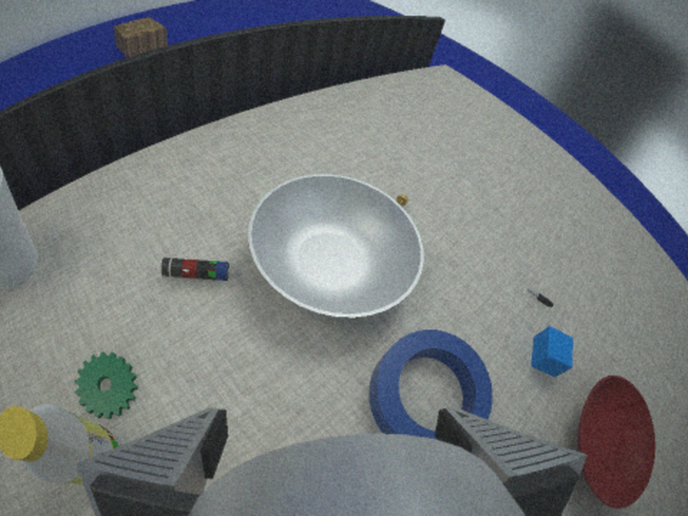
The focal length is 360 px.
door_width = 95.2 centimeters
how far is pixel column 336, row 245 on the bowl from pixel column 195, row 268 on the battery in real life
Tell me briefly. Close to 14.7 centimeters.
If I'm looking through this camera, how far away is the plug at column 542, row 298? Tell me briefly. Around 39.9 centimeters.
